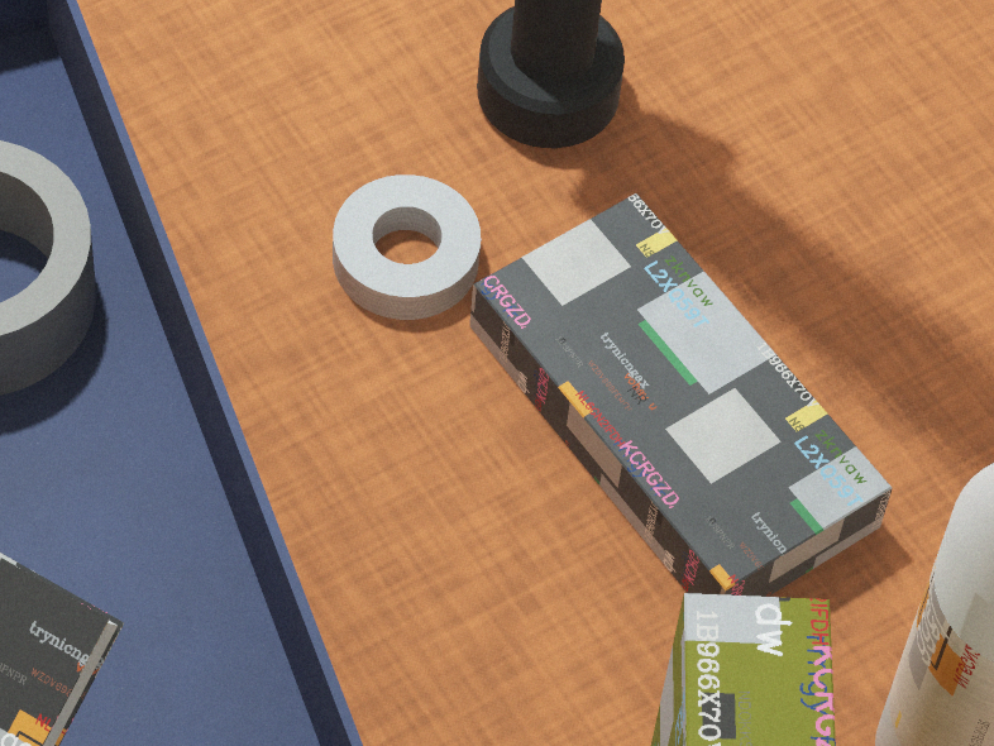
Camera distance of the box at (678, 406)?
about 1.43 metres

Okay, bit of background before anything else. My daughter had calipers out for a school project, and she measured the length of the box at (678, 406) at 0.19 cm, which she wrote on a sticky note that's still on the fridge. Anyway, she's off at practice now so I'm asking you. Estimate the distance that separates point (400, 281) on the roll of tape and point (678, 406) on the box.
about 0.14 metres

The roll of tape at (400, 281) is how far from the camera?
about 1.48 metres

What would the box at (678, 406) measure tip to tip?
That 0.19 cm doesn't fit this picture. I'd estimate 0.19 metres.

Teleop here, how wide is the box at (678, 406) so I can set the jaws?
about 0.1 metres

